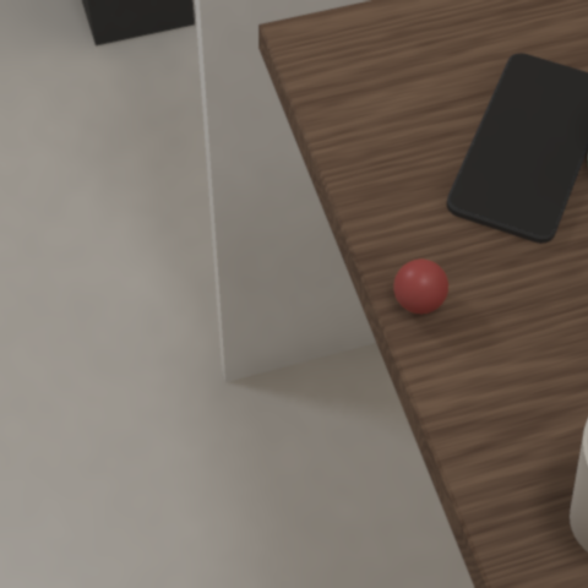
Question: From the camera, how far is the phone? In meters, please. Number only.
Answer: 0.896

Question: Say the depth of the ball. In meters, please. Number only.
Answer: 0.804

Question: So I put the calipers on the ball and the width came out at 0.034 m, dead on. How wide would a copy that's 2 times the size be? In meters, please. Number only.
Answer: 0.068

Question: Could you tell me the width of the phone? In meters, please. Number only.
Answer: 0.076

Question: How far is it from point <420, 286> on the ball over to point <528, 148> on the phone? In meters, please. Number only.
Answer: 0.159

